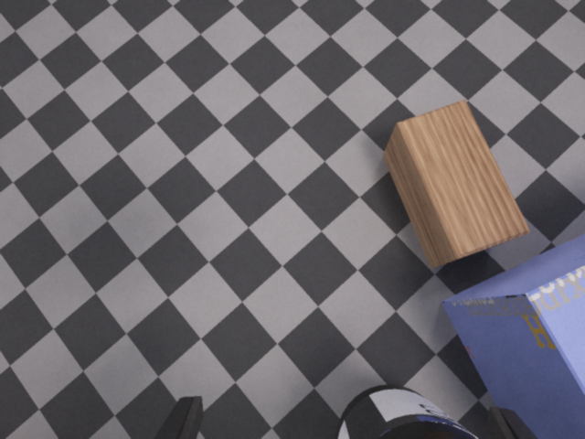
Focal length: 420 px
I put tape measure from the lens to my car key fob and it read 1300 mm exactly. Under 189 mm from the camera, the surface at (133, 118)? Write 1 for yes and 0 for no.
0

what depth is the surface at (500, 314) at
157 mm

